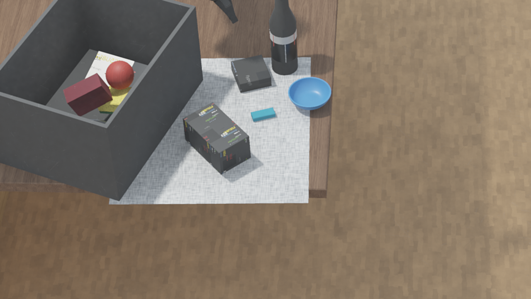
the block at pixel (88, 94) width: 0.09 m
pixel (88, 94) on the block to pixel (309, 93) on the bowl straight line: 0.5 m
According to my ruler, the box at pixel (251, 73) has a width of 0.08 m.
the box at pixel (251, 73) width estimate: 0.08 m
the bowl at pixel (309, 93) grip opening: 0.1 m
